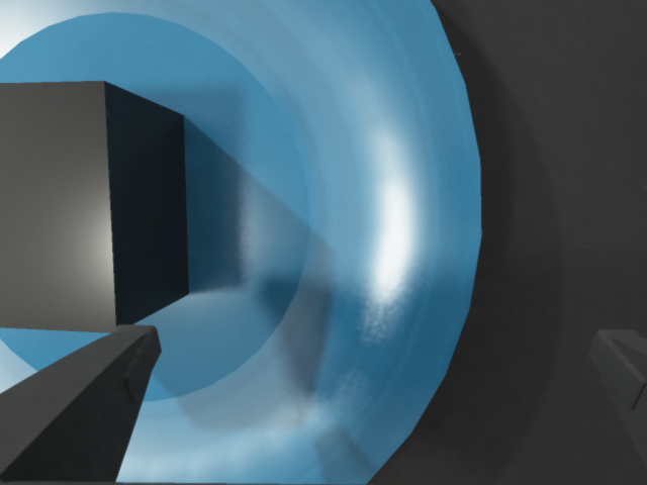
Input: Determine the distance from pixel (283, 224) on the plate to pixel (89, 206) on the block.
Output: Around 5.6 centimetres.
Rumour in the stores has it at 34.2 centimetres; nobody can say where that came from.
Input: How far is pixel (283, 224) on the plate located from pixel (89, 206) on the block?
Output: The distance is about 5.6 centimetres.
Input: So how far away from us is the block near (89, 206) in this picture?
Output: I'd say 9.8 centimetres.
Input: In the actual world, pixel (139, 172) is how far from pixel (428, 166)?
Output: Looks like 7.8 centimetres.
